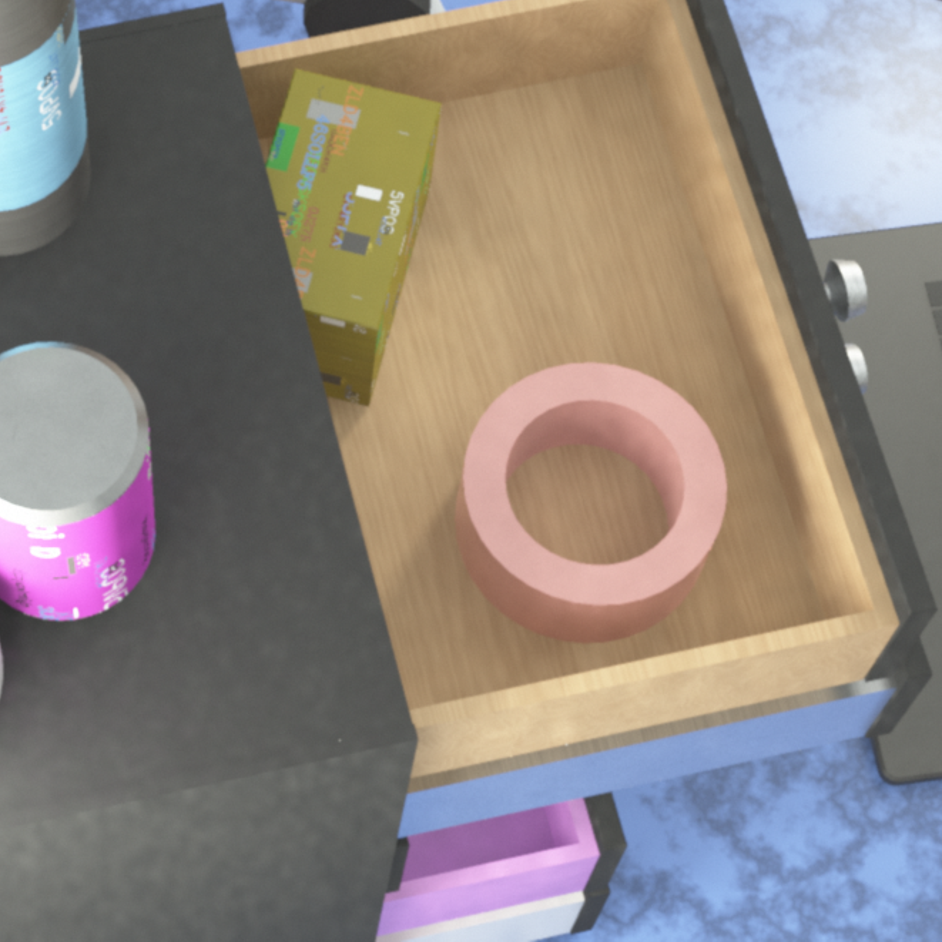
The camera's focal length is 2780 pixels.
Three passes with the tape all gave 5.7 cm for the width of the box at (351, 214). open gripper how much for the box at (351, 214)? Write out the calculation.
Physical span ≈ 5.7 cm (given)
There's nothing to calculate: the width is 5.7 cm.
